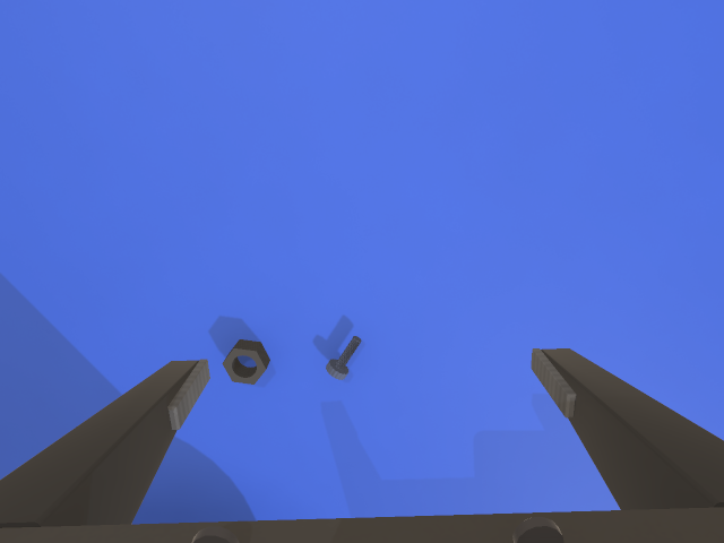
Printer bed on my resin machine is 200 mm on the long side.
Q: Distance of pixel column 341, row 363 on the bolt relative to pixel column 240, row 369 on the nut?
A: 44 mm.
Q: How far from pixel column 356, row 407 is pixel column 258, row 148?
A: 118 mm.
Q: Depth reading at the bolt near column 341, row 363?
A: 200 mm.
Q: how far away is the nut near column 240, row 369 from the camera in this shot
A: 206 mm.
